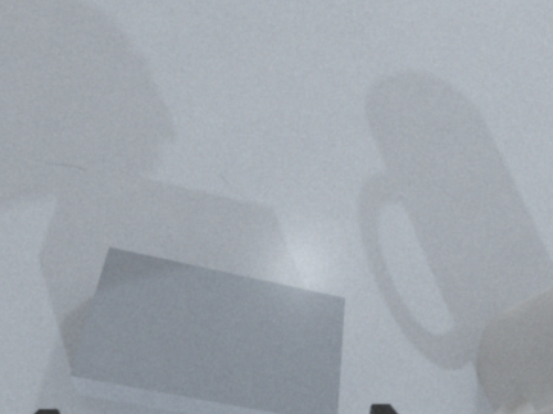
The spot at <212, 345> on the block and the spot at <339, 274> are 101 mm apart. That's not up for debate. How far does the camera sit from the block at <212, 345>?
It's 215 mm away.

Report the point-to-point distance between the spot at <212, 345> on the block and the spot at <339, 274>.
No need to estimate: it's 101 mm.

